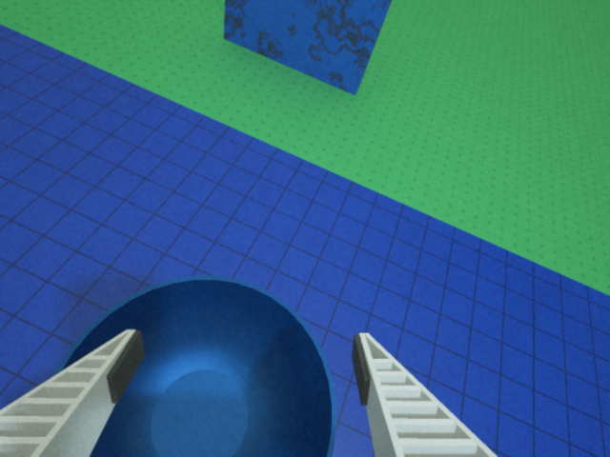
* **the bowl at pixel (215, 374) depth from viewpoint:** 26.9cm
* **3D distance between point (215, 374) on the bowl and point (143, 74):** 140.3cm
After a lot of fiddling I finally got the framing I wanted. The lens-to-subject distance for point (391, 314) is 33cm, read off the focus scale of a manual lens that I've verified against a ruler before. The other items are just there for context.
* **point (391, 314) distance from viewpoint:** 33cm
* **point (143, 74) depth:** 137cm
